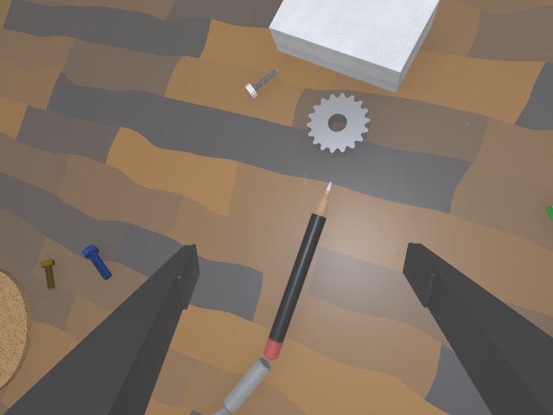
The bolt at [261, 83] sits 20.5 cm from the camera.
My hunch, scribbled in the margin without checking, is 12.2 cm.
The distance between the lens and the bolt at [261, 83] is 20.5 cm.
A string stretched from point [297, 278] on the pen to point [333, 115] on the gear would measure 9.9 cm.
